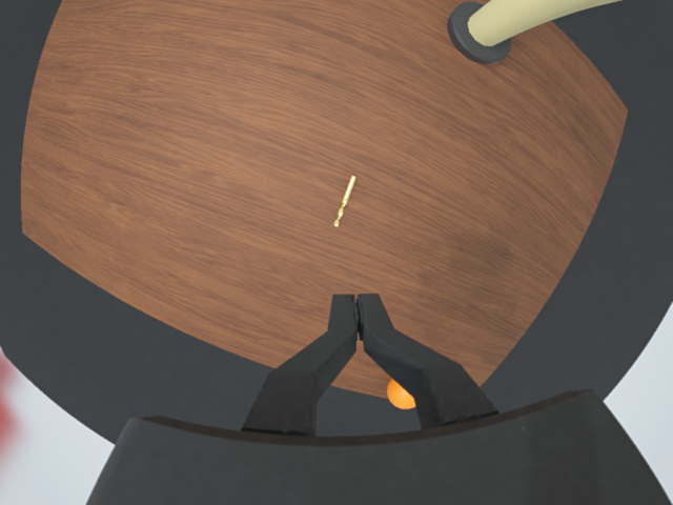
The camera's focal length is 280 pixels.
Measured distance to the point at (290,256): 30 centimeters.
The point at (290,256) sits 30 centimeters from the camera.
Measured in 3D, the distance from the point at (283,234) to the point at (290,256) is 2.6 centimeters.
